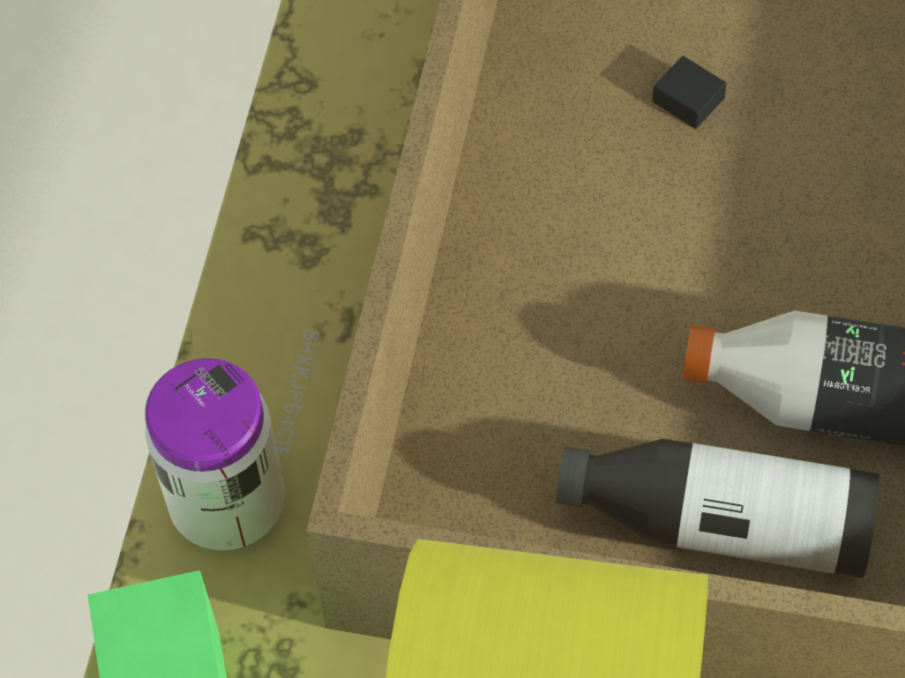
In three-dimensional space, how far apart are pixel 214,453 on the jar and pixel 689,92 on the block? roughly 380 millimetres
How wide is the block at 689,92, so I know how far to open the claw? My estimate is 36 millimetres.
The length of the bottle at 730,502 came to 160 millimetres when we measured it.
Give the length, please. 160 millimetres end to end.
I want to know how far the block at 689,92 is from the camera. That's 1295 millimetres.
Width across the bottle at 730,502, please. 53 millimetres wide.
